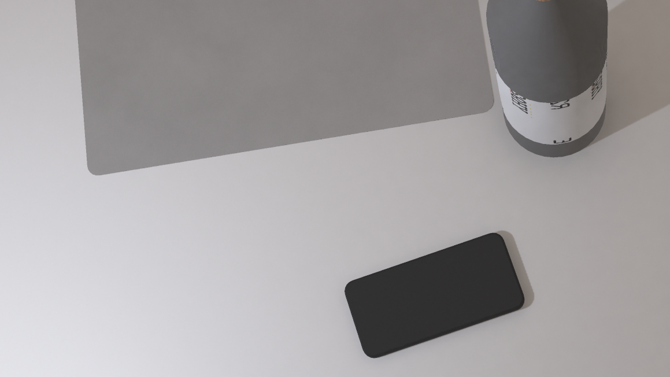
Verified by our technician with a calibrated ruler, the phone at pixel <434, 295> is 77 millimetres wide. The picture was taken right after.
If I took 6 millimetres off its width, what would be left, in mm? 71 millimetres
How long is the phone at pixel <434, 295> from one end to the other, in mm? 159 millimetres
